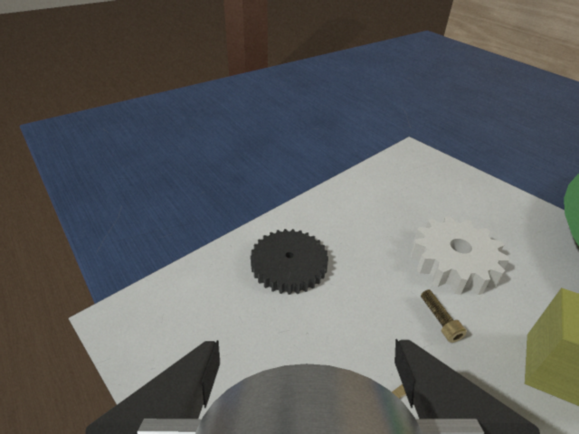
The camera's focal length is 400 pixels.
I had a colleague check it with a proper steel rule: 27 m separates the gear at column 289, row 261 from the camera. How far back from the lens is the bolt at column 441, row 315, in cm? Close to 24.1 centimeters.
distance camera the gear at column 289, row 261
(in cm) 27 m can't be right. It looks like about 27 centimeters.
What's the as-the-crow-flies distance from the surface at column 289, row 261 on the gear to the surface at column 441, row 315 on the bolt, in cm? About 9.9 centimeters.
